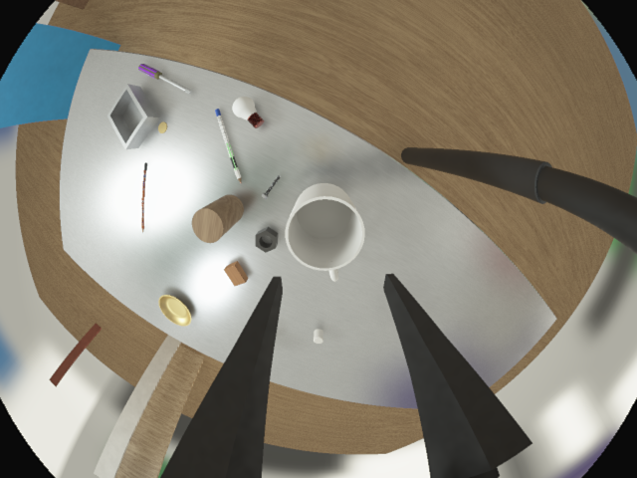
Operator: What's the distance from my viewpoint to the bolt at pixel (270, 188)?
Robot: 12 inches
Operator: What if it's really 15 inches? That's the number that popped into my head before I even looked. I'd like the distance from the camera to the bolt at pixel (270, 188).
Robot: 12 inches
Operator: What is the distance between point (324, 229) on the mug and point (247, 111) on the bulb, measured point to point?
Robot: 8 inches
